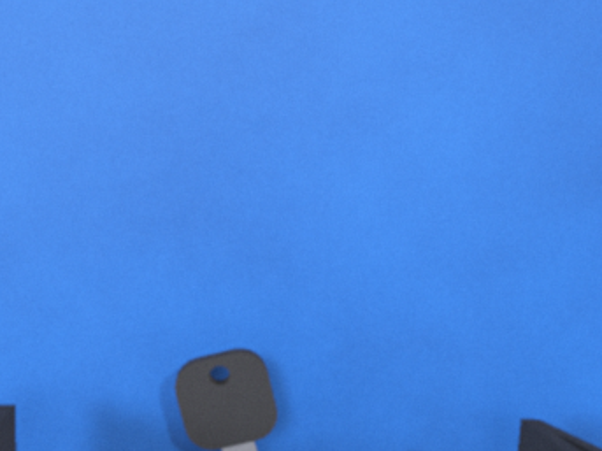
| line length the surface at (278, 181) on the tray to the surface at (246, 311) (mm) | 26 |
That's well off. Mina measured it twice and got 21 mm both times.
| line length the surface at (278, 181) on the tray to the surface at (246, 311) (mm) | 21 |
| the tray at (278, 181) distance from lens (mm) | 112 |
